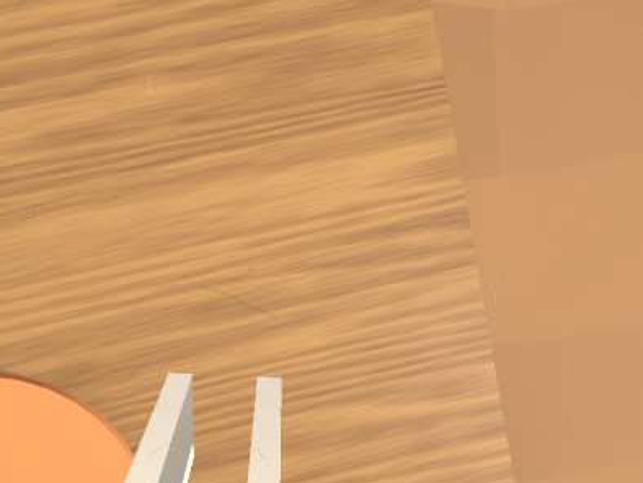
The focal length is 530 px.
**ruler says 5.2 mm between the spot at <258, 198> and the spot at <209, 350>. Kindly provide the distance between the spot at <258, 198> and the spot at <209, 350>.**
5.2 mm can't be right. It looks like about 5.2 cm.

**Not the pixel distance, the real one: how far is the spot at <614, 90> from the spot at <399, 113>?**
Estimated: 7.6 cm.

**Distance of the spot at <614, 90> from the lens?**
Looks like 19.1 cm.

